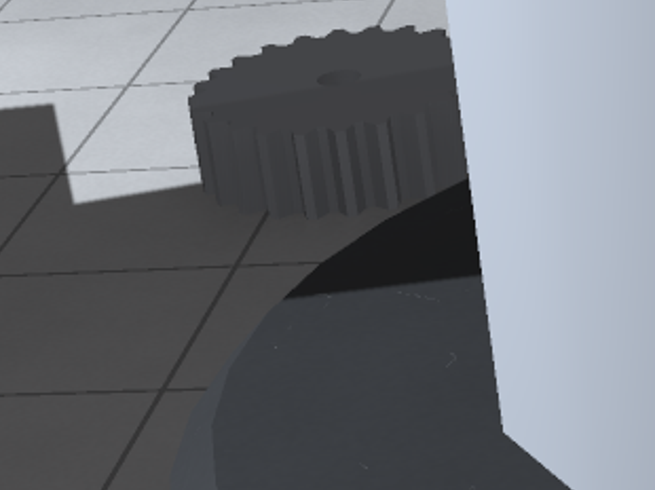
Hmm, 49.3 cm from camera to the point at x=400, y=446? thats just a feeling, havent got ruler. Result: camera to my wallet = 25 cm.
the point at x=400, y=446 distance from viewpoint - 22 cm
